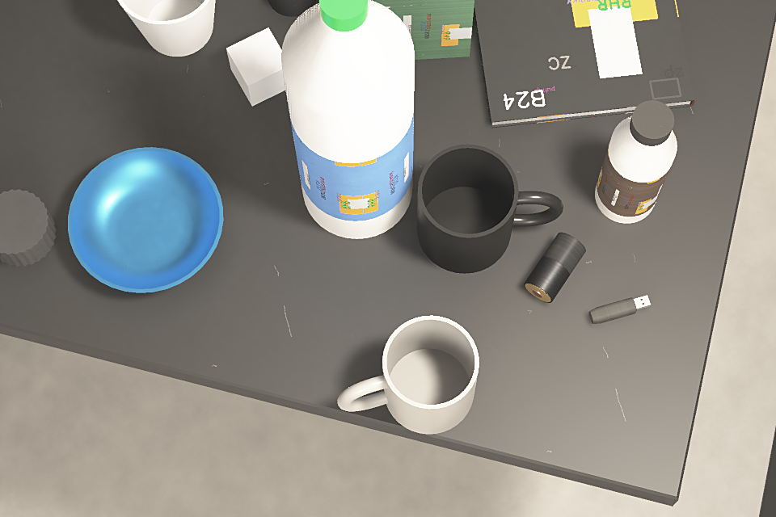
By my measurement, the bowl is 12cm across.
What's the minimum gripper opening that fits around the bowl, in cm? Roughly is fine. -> 12cm
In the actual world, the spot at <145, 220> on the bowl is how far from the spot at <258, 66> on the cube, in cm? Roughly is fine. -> approximately 15cm
